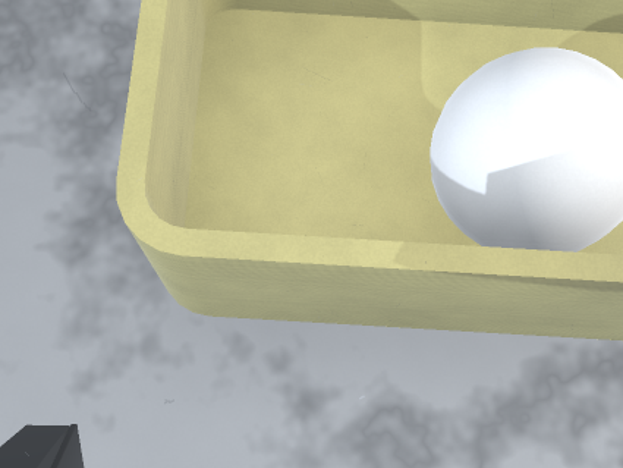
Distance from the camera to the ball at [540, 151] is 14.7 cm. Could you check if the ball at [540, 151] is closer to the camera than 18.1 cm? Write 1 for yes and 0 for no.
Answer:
1
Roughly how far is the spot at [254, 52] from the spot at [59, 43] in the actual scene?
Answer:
Approximately 5.9 cm.
